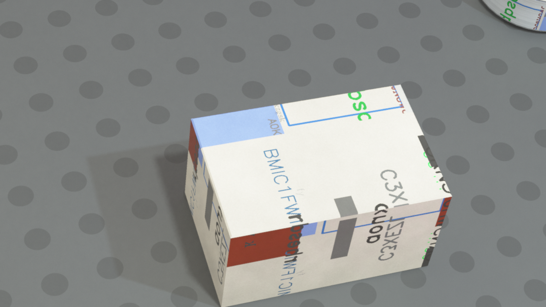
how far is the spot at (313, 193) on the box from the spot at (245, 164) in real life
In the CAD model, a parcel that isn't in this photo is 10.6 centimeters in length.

3.9 centimeters

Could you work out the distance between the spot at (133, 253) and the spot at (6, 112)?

12.5 centimeters

